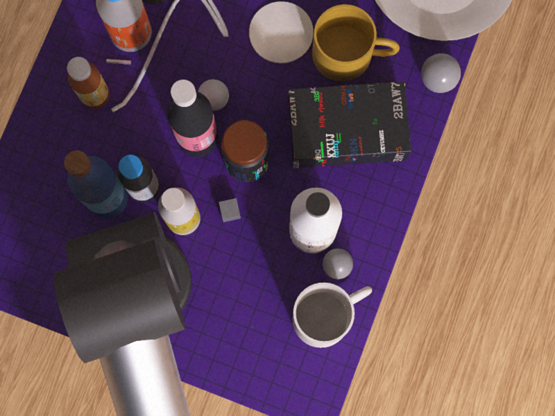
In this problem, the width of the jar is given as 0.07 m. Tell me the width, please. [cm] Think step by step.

Real size ≈ 7.0 cm (given)
Answer: 7.0 cm
